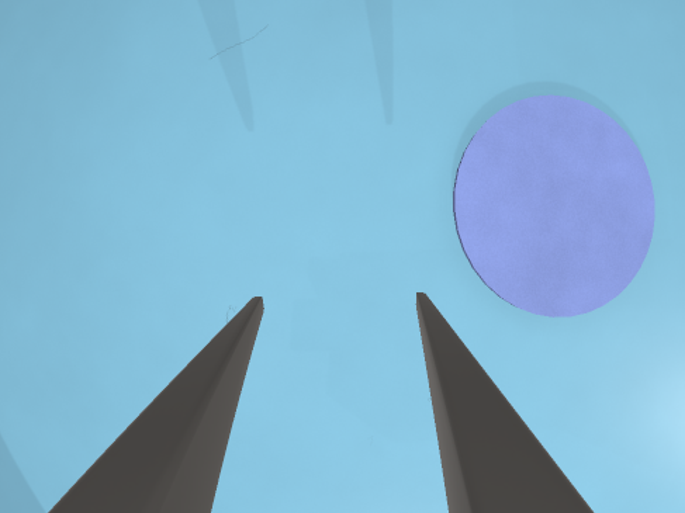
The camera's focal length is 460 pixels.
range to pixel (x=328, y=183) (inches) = 7
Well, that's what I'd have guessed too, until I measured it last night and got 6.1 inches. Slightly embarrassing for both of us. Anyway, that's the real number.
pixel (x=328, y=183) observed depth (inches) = 6.1
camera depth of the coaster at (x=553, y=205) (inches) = 5.8
